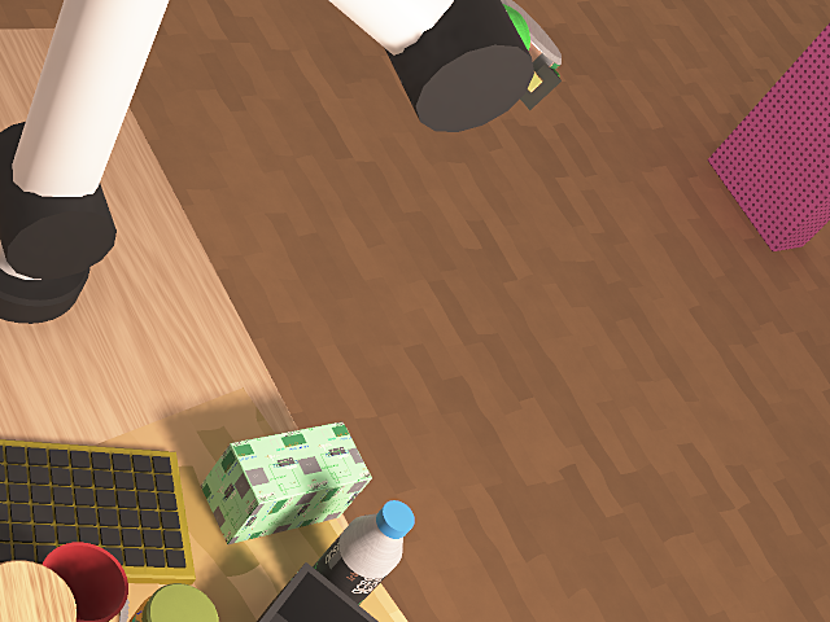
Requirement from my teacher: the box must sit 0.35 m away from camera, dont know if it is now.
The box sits 1.37 m from the camera.
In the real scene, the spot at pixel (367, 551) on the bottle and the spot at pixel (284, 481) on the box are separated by 0.11 m, point to point.
